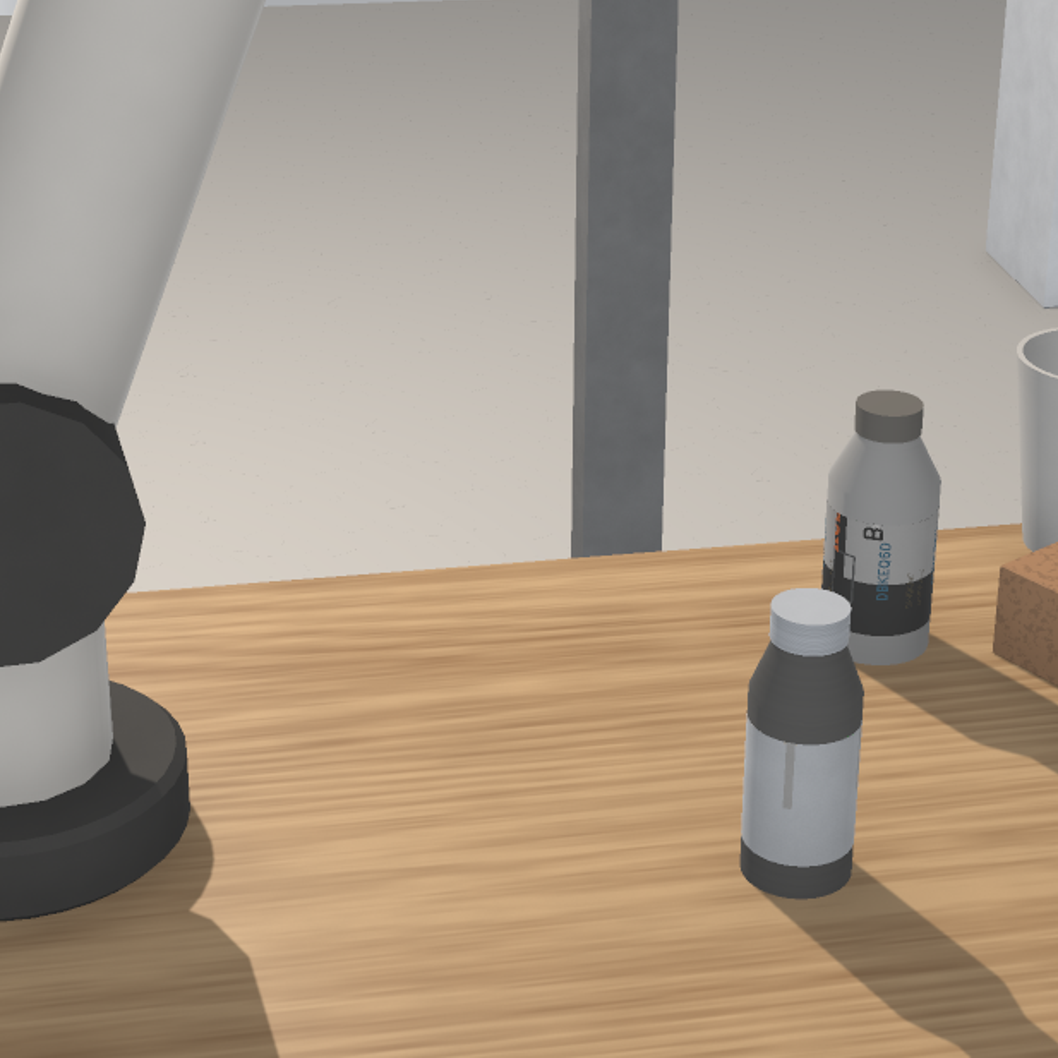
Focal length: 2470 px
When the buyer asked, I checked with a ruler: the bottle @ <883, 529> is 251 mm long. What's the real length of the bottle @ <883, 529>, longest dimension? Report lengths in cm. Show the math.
Real span = 25.1 cm, as given
No estimate is needed, so the answer is 25.1 cm.
